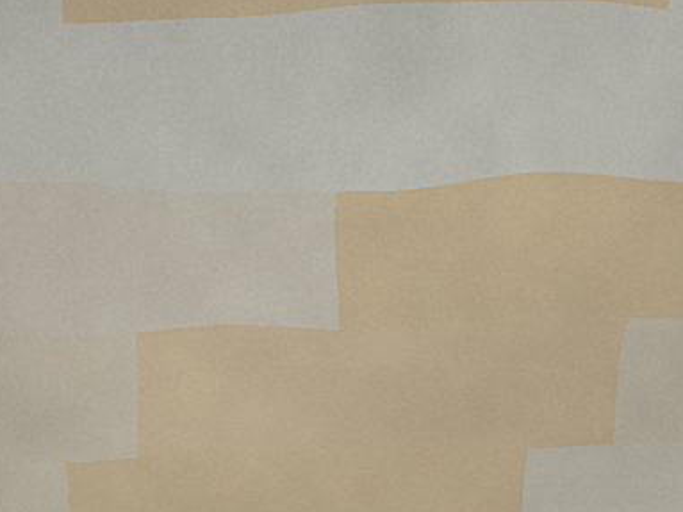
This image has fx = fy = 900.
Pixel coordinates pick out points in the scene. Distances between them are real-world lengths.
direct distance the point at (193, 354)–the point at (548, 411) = 8 cm
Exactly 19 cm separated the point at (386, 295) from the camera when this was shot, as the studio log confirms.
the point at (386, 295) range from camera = 19 cm
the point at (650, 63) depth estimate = 18 cm
